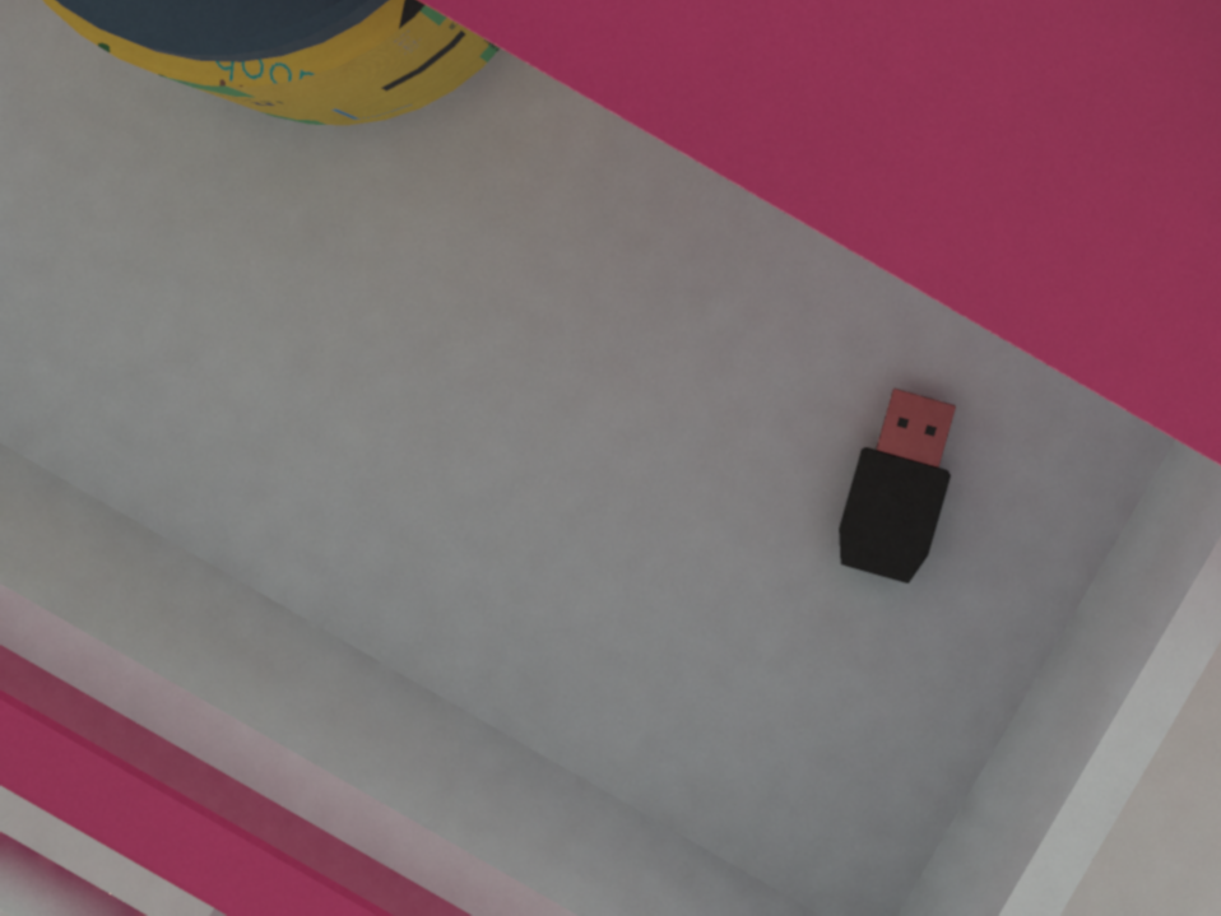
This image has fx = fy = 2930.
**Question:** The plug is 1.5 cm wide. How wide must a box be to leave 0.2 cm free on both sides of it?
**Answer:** 1.9 cm

